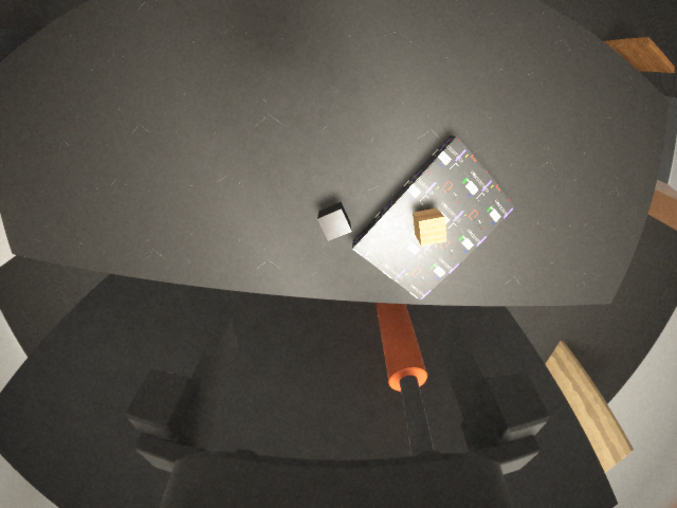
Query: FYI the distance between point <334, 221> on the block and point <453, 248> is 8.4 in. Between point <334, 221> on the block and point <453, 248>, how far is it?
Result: 8.4 in.
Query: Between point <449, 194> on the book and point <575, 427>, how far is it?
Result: 37.3 in.
